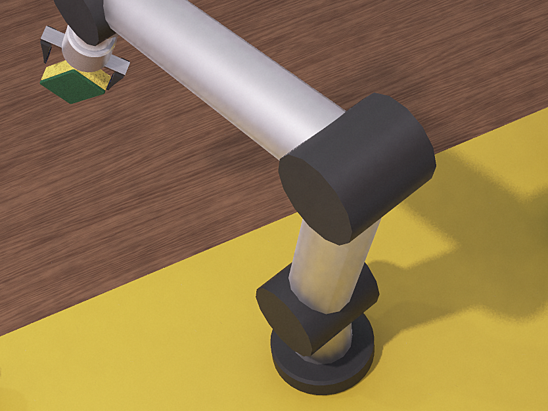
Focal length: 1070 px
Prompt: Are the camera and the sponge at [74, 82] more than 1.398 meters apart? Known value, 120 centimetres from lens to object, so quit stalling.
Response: no

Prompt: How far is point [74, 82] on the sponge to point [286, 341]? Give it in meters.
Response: 0.397 meters

